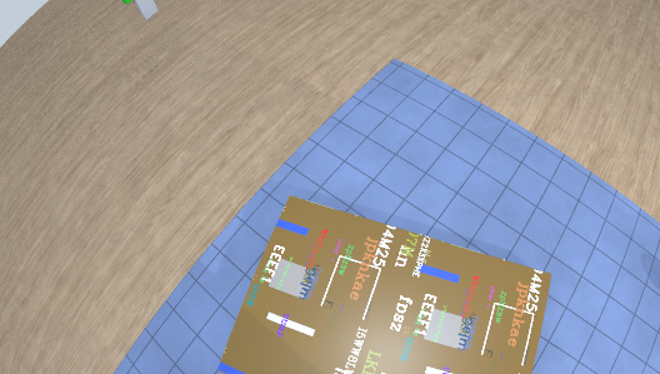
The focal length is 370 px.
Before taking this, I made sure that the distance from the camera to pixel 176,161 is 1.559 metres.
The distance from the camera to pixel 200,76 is 1.816 metres.
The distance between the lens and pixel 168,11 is 2.261 metres.
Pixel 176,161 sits 1.559 metres from the camera.
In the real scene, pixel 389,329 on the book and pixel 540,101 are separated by 1.597 metres, point to point.
